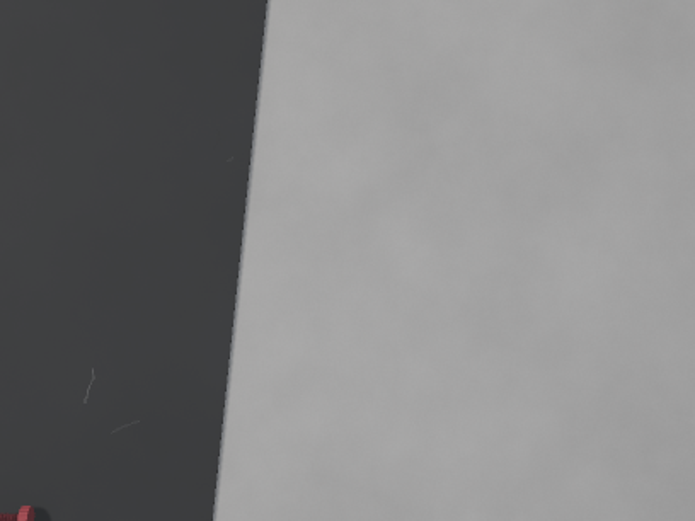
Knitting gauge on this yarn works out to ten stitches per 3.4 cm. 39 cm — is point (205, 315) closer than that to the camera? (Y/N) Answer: Y.
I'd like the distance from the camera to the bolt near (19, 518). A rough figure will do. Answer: Along the camera's viewing axis, the bolt near (19, 518) is 31 cm out.
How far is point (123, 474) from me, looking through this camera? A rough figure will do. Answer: Measured from the camera, point (123, 474) is 32 cm away.
